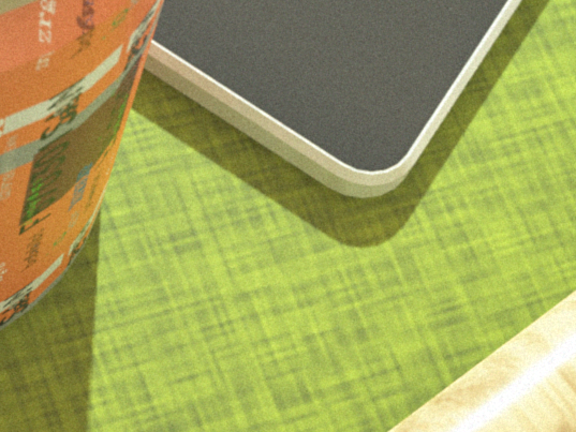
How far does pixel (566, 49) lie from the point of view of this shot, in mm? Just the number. 351
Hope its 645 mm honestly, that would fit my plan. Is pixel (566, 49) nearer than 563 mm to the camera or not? Yes
